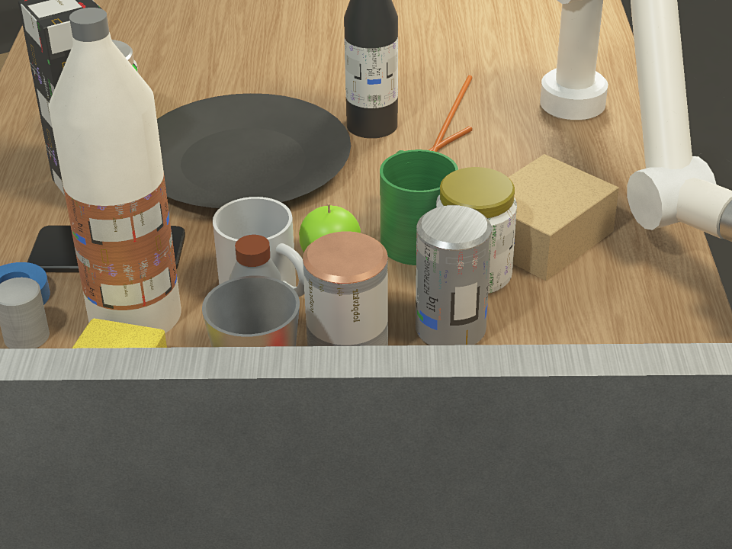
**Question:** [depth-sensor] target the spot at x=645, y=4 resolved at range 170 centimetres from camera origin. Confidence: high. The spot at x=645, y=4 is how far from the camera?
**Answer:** The stated value is 170 centimetres.

